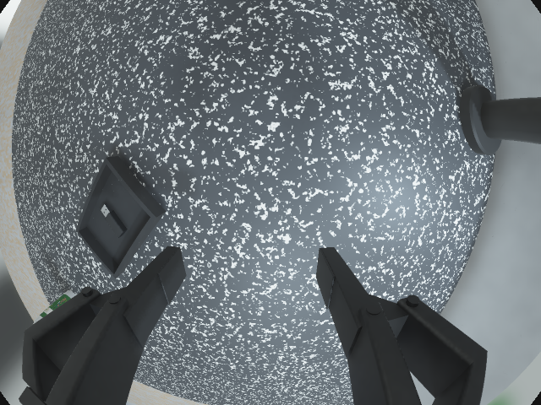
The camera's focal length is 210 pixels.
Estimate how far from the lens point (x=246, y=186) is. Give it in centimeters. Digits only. 18.2
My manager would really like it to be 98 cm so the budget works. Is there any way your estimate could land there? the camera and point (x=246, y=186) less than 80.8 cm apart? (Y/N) Y.
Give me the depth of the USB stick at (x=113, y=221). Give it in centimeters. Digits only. 18.1
